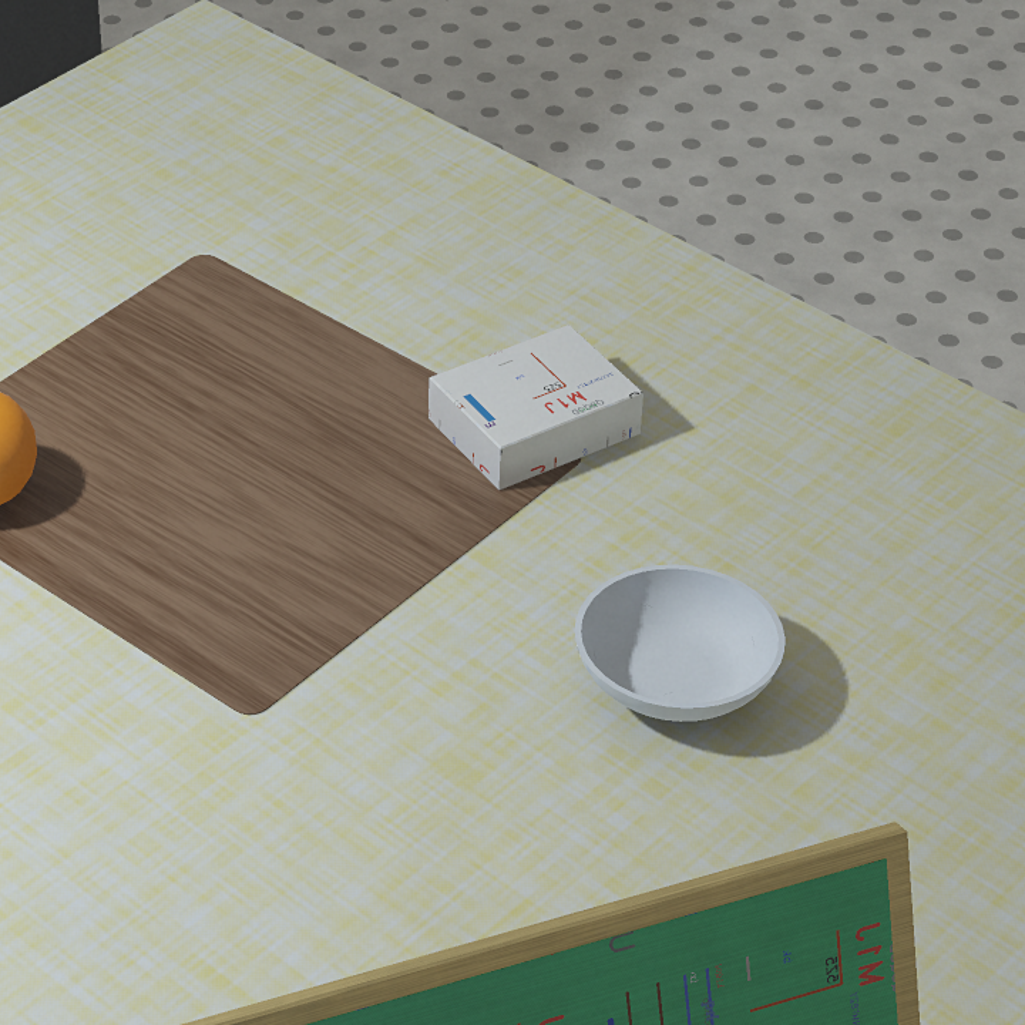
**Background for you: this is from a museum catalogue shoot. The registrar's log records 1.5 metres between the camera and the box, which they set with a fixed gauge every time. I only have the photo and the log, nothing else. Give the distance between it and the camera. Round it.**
I'll go with the given 1.5 metres.

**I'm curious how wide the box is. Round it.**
0.1 metres

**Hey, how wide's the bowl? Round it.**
0.1 metres wide.

